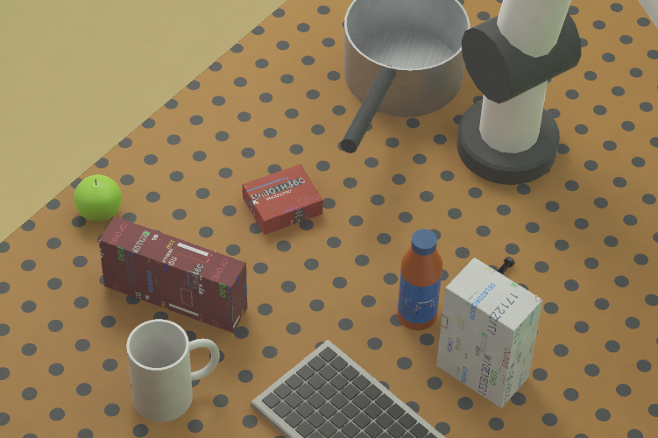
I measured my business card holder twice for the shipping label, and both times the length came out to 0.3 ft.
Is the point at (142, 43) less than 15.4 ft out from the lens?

yes

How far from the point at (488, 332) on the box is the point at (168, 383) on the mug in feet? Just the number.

1.2

